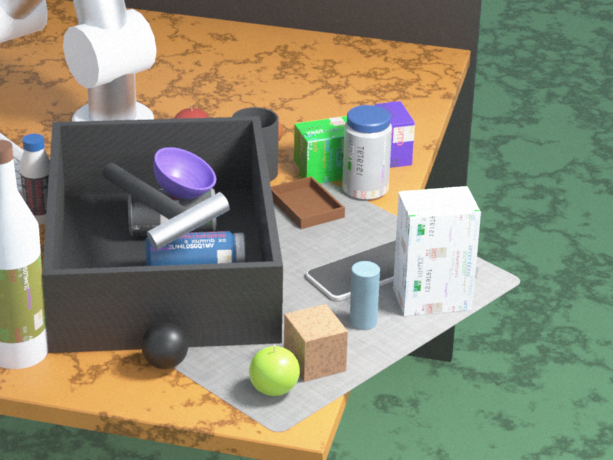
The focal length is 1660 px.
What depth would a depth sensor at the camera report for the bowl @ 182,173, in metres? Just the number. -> 2.36
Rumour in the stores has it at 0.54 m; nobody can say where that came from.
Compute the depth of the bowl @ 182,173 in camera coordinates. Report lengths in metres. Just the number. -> 2.36
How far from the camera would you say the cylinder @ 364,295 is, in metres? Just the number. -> 2.16
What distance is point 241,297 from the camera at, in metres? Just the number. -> 2.12
